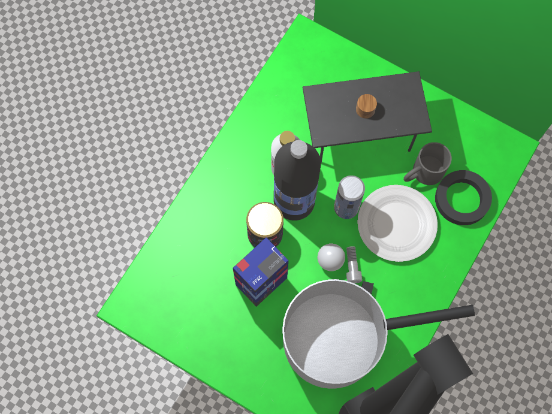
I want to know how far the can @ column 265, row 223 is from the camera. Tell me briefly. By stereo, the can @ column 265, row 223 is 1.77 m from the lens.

Using the given value, 1.77 m.

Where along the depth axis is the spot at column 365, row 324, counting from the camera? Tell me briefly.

The camera is 1.82 m from the spot at column 365, row 324.

